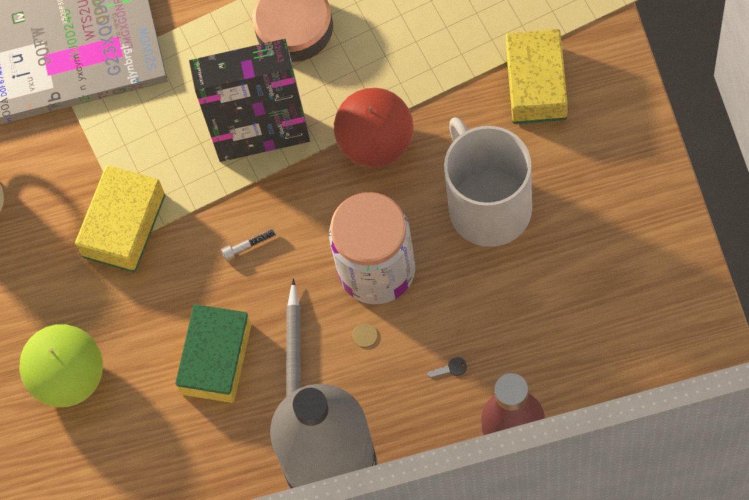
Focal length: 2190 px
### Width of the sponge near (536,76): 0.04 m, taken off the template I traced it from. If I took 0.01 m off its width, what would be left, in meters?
0.03 m

